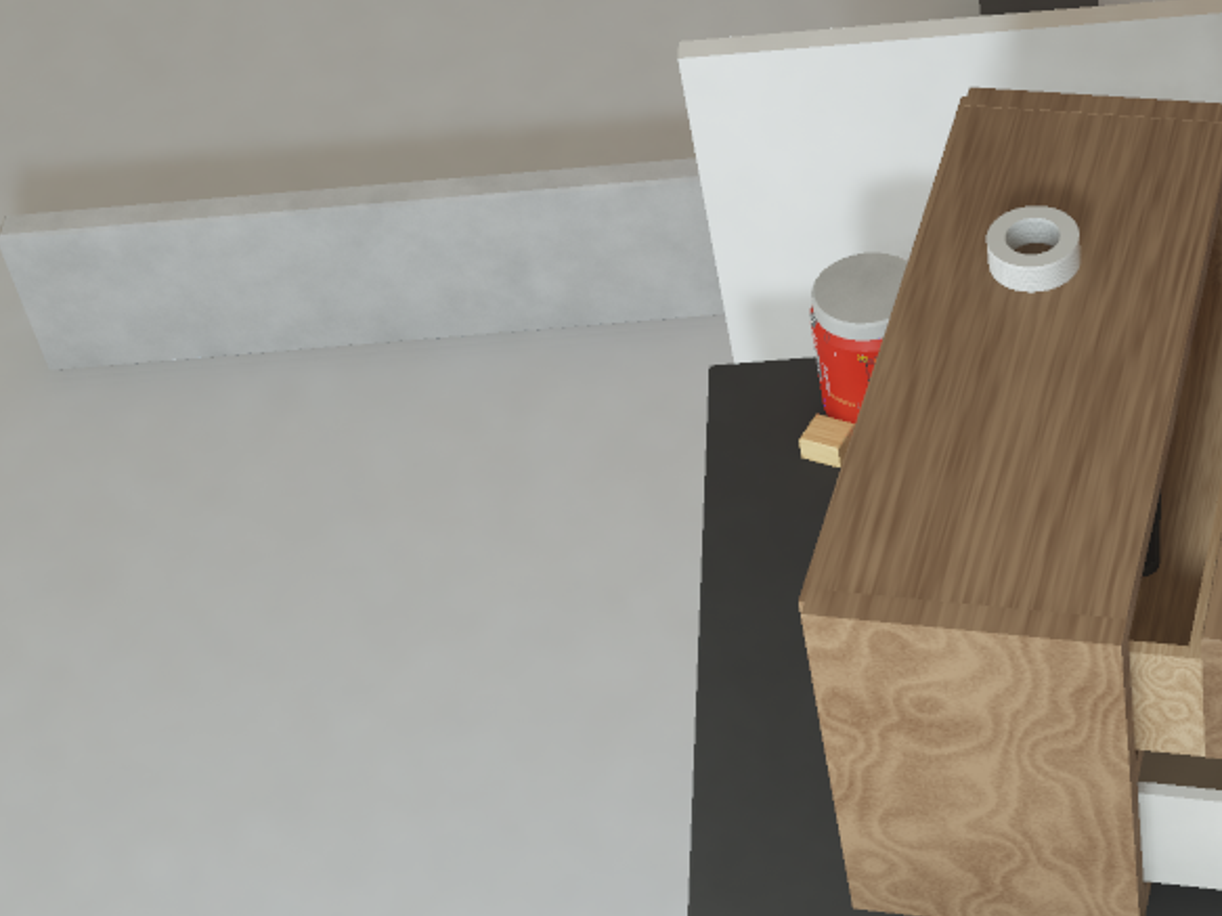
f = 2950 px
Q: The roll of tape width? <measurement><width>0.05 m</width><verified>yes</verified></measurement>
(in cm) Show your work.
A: Physical size: about 5.0 cm (as stated)
Answer: 5.0 cm
